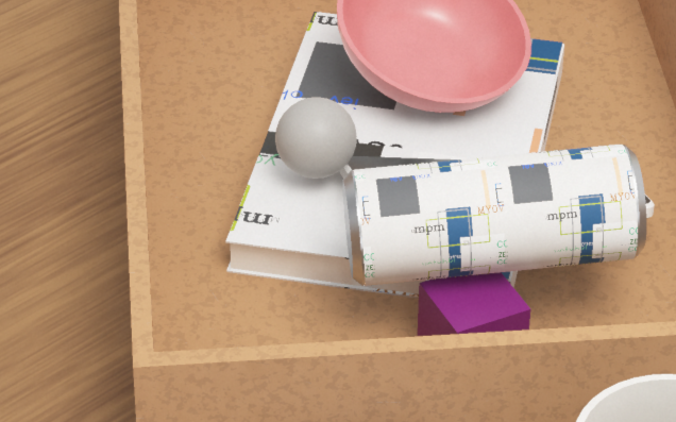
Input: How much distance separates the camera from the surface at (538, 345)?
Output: About 1.013m
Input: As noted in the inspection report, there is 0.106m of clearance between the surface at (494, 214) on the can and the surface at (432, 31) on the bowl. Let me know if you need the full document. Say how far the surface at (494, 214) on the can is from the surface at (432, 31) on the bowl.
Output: 0.106m
